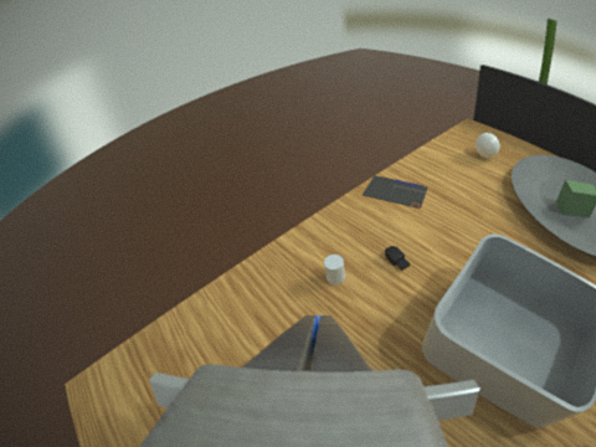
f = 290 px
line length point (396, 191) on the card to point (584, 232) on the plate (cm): 29.2
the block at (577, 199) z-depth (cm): 27.5
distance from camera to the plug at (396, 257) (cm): 30.7
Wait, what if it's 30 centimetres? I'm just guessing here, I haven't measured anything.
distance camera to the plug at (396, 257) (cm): 30.7
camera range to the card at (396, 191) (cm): 40.3
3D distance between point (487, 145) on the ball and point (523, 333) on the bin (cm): 32.4
